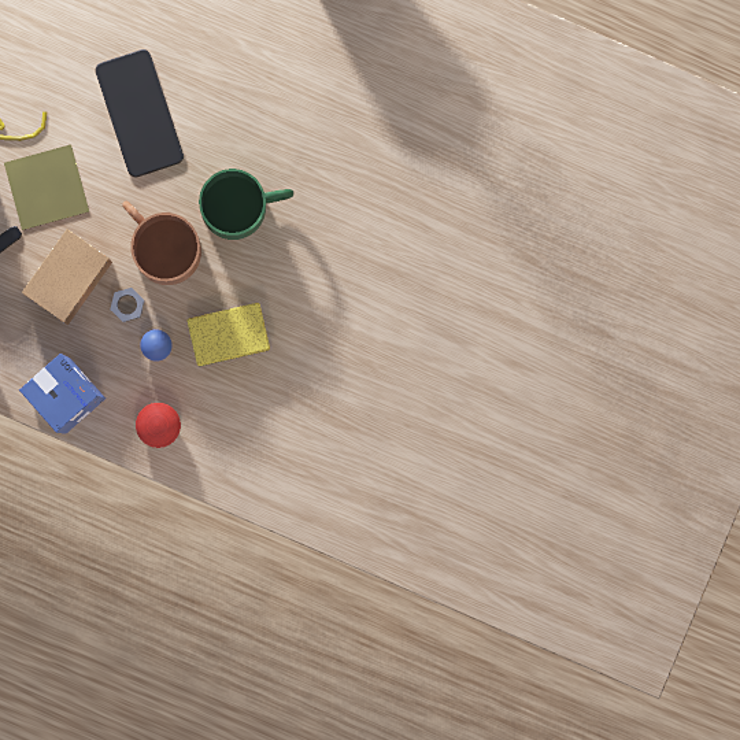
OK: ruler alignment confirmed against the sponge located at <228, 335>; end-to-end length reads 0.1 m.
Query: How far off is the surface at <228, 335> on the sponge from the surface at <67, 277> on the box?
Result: Approx. 0.2 m
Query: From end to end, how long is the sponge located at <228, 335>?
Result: 0.1 m
